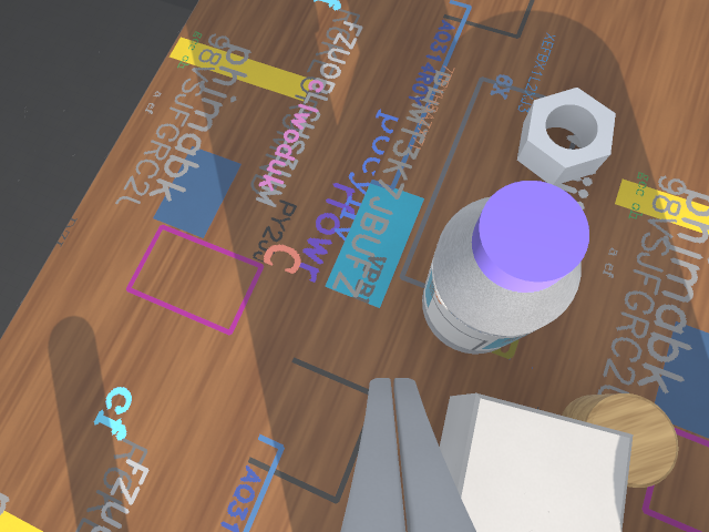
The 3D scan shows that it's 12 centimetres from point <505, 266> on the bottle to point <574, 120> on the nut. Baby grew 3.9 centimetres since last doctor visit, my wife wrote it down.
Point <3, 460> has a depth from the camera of 18.2 centimetres.
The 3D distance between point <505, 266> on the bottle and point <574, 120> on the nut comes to 12 centimetres.
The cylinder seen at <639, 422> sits 14.6 centimetres from the camera.
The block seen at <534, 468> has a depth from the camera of 11.6 centimetres.
